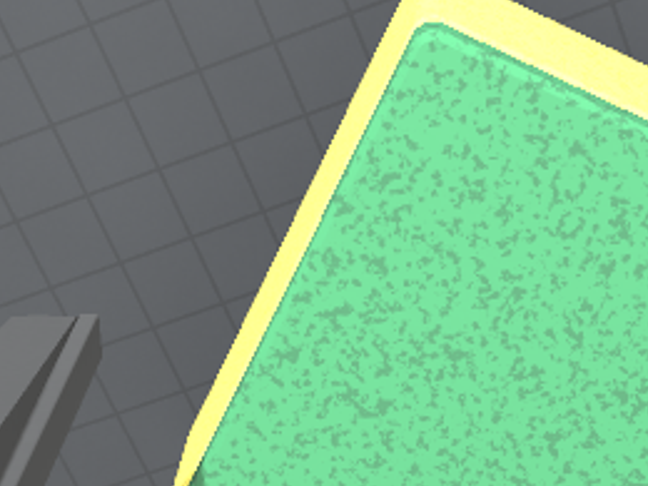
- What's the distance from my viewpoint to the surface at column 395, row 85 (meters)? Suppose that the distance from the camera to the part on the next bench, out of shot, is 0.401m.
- 0.161m
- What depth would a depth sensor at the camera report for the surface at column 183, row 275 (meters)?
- 0.215m
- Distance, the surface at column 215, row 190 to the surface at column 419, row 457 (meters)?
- 0.054m
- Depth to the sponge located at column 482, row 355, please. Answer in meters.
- 0.173m
